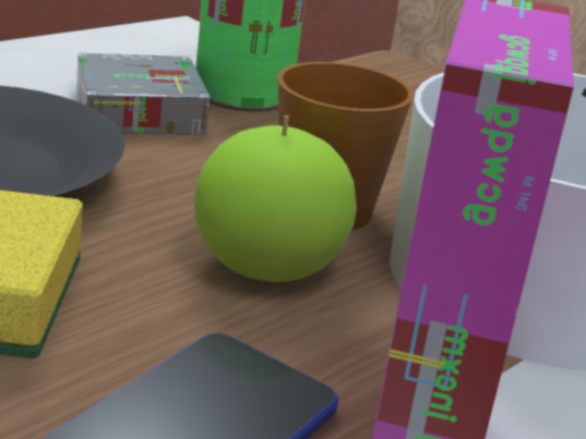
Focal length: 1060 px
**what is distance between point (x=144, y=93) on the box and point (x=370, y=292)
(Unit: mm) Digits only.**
229

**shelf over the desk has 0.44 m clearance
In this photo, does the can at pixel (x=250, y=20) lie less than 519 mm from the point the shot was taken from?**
No

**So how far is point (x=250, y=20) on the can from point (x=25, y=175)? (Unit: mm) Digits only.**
202

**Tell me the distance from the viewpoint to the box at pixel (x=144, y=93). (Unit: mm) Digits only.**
693

